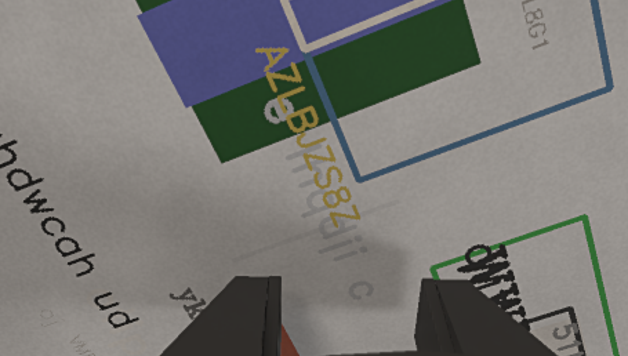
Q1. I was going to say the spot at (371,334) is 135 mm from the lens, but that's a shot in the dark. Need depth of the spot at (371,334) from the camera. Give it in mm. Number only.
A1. 140

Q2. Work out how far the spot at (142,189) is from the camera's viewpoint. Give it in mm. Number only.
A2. 123

